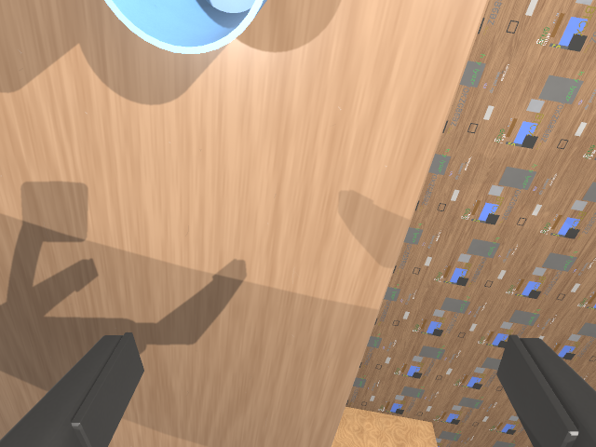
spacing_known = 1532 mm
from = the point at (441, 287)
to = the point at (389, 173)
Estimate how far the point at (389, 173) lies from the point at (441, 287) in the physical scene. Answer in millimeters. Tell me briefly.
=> I get 1532 mm.
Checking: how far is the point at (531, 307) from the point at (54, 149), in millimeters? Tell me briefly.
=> I get 1977 mm.
